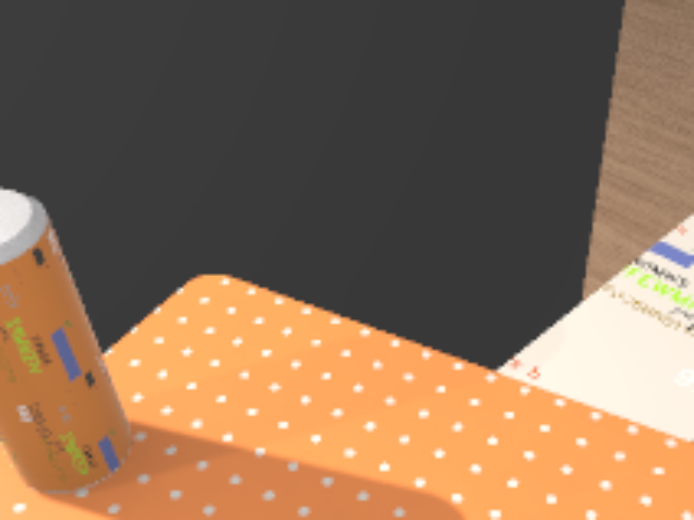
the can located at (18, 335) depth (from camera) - 33.8 cm
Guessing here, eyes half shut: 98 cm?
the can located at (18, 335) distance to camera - 33.8 cm
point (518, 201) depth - 105.4 cm
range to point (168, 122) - 66.8 cm
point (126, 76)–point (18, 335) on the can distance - 33.1 cm
